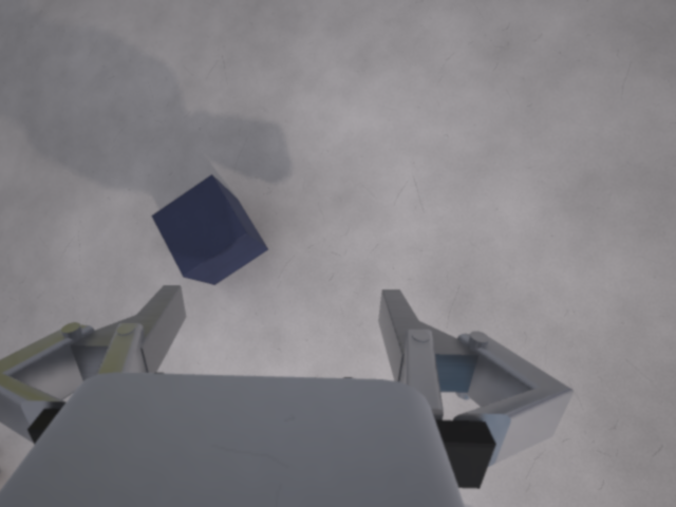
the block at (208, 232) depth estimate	16.9 cm.
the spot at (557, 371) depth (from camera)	18.2 cm.
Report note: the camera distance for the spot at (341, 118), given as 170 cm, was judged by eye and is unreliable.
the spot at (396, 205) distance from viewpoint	20.4 cm.
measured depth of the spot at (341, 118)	21.7 cm.
